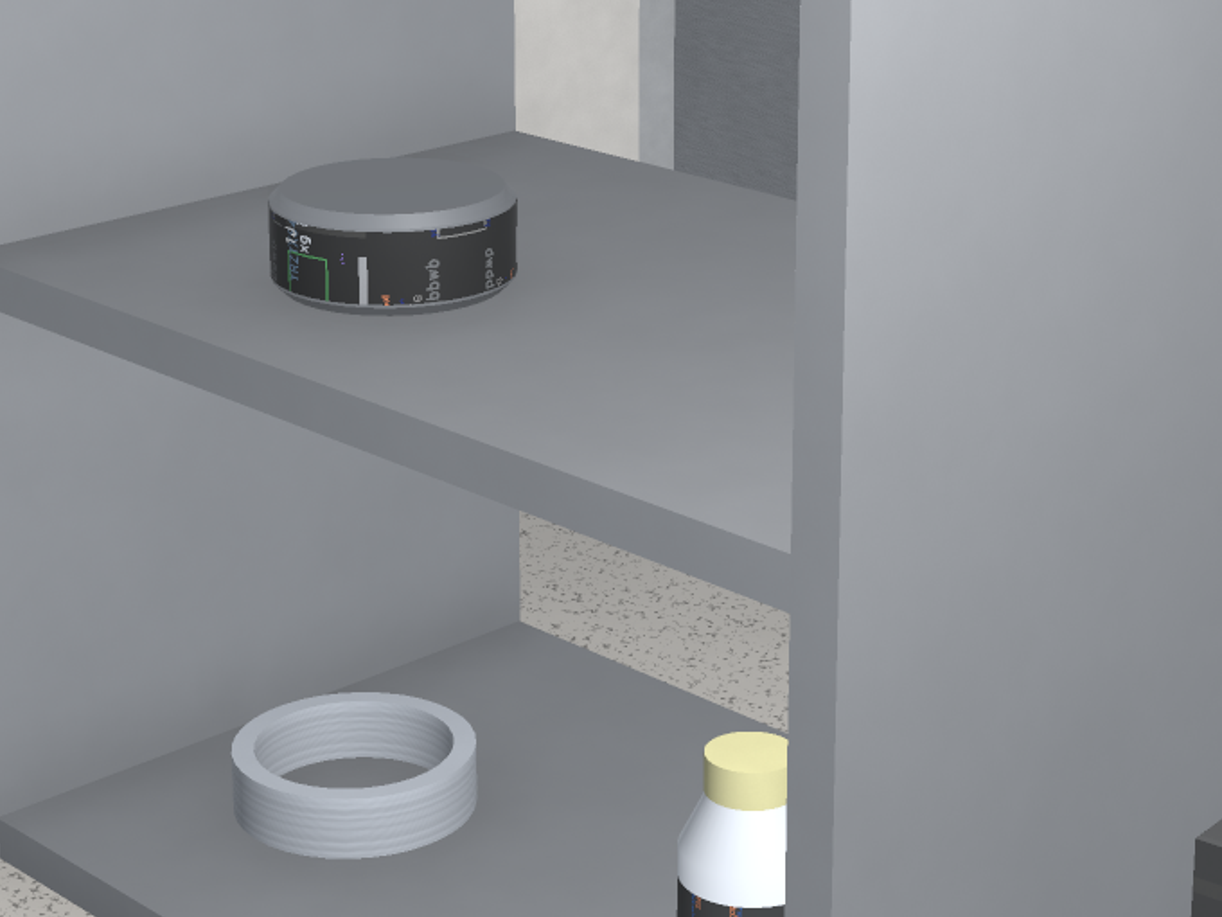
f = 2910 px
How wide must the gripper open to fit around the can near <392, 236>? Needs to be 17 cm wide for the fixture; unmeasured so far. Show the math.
Distance from the camera ≈ 98.1 cm
Opposite edges: (270, 237), (516, 237)
Apparent size = 516 − 270 = 246 px
Real size = distance from the camera × apparent size / focal length = 98.1 × 246 / 2910 = 8.3 cm
